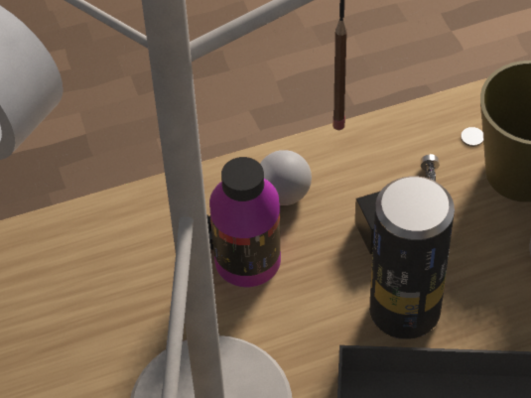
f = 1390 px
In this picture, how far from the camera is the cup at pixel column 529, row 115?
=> Around 111.3 centimeters
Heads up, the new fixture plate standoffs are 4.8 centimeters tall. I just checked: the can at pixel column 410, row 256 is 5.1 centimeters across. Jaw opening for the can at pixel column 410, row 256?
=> 5.1 centimeters
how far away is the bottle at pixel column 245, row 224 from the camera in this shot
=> Around 98.7 centimeters
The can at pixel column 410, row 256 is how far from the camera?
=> Around 93.3 centimeters
